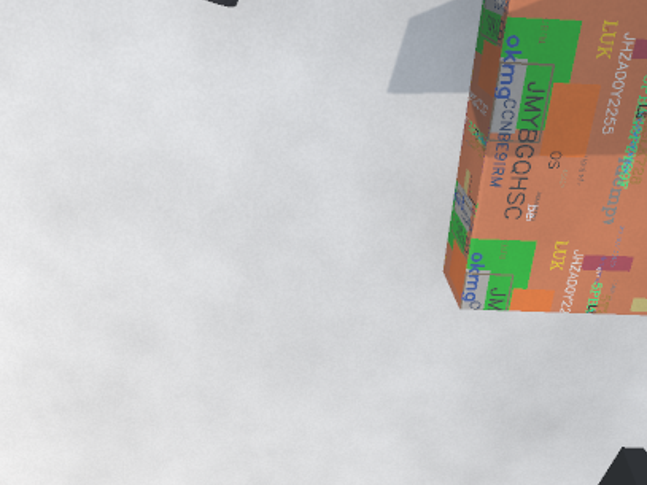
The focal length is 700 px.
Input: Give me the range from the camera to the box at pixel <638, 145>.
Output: 173 mm
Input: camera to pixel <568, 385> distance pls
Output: 232 mm
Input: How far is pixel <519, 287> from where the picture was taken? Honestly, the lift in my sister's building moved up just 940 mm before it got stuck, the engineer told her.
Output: 188 mm
